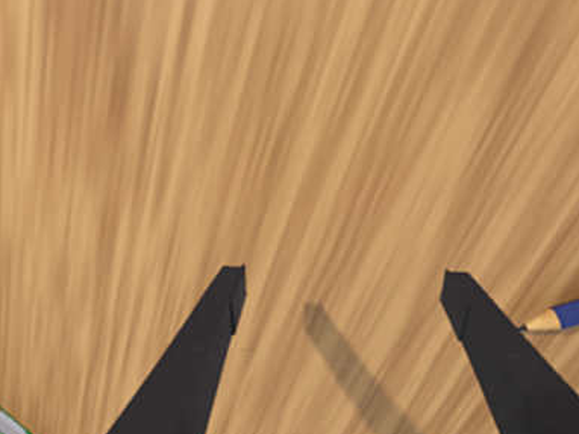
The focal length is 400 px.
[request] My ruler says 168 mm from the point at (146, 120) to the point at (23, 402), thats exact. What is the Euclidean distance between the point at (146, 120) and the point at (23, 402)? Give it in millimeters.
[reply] According to the information above, 168 millimeters.
